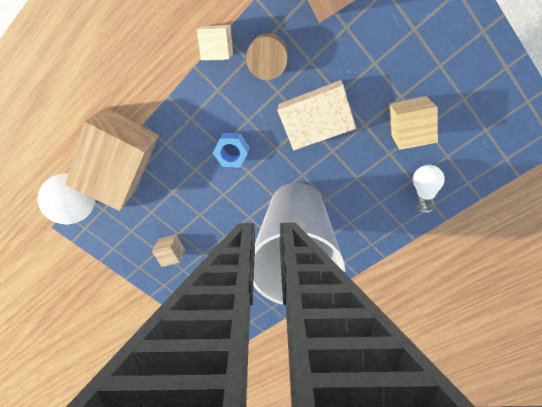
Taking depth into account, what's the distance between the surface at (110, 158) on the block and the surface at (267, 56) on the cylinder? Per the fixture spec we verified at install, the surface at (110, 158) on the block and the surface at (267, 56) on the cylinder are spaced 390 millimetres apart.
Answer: 390 millimetres.
